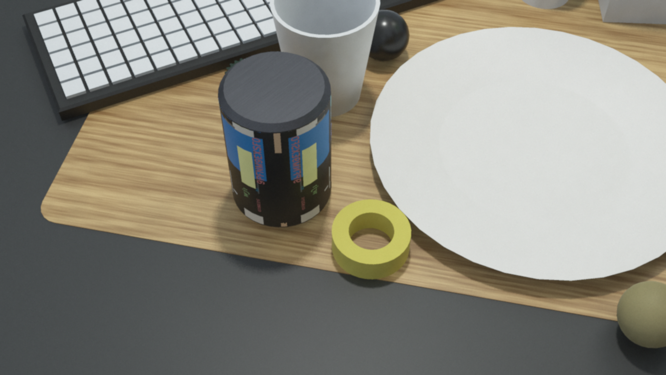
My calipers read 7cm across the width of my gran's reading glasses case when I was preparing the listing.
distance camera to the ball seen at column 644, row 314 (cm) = 53
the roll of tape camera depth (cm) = 57
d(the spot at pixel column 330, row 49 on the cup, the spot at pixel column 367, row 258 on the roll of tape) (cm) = 15
